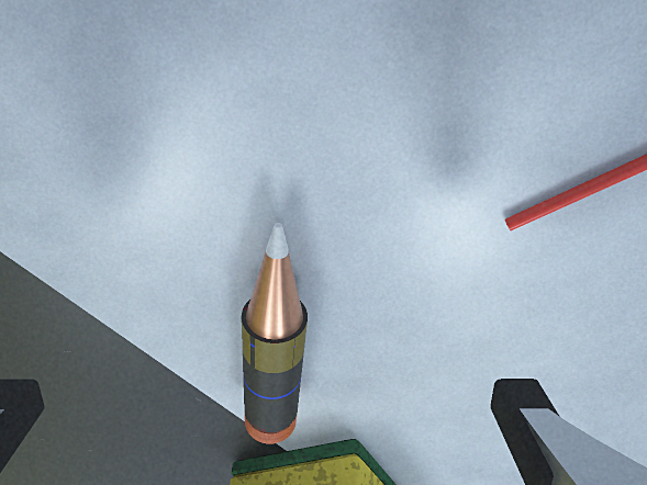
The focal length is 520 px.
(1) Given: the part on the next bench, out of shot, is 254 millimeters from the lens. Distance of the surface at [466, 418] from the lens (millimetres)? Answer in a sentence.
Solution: The surface at [466, 418] sits about 204 millimeters away.
